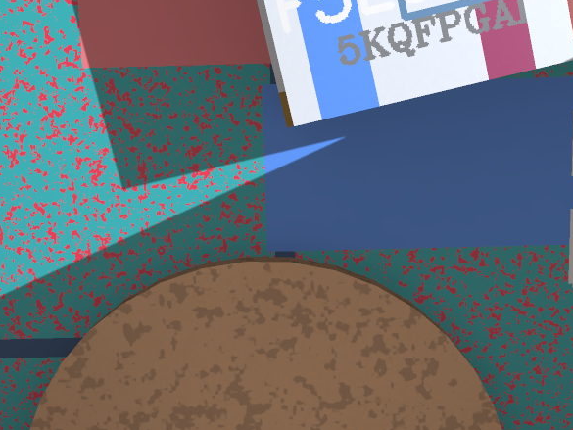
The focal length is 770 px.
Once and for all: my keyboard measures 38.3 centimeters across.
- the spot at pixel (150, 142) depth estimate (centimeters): 13.1
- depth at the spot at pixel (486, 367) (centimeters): 13.7
